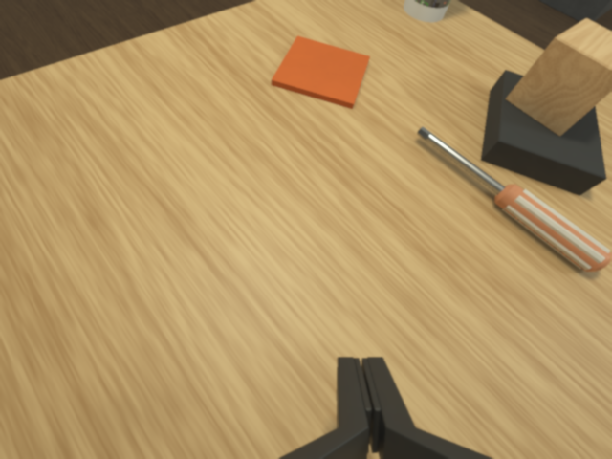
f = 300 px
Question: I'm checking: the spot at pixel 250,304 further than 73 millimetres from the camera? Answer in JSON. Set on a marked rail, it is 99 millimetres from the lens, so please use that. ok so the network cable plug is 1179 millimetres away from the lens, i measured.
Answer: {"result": true}

